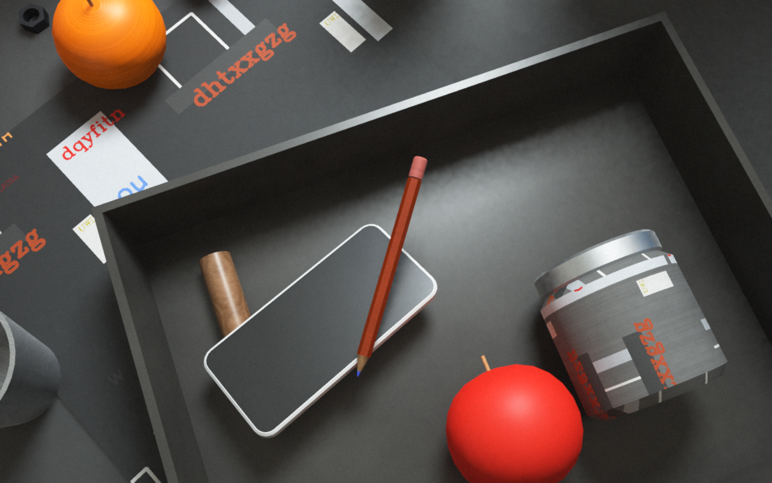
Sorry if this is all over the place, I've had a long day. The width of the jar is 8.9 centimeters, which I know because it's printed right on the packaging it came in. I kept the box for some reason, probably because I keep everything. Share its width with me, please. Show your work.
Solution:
Actual size ≈ 8.9 cm (from the question)
Answer: 8.9 cm
